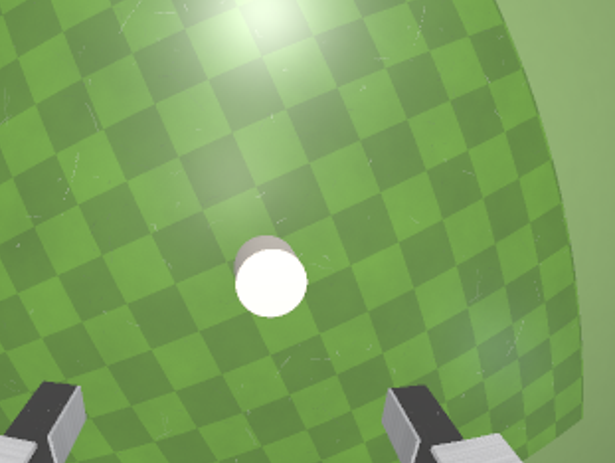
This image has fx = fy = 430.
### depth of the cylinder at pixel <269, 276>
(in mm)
233 millimeters

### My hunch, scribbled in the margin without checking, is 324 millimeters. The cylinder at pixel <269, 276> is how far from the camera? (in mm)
233 millimeters

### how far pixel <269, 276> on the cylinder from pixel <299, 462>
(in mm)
175 millimeters

